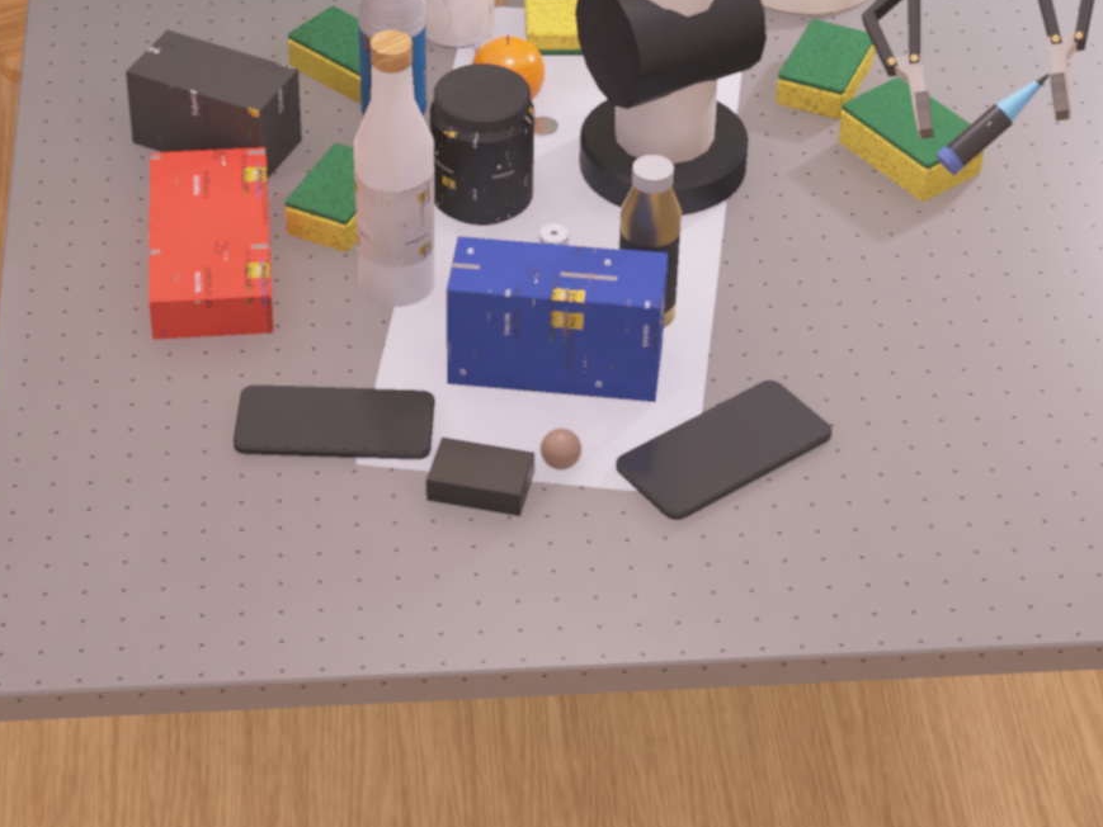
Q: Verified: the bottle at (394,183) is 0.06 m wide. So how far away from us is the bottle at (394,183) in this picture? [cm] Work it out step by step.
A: Real size = 6.0 cm (as stated)
Opposite edges: (354, 169), (433, 168)
Apparent size = √((433 - 354)² + (169 - 168)²) = 79 px
Focal length ≈ 2890 px
Depth = focal length × real size / apparent size = 2890 × 6.0 / 79 = 219.5 cm
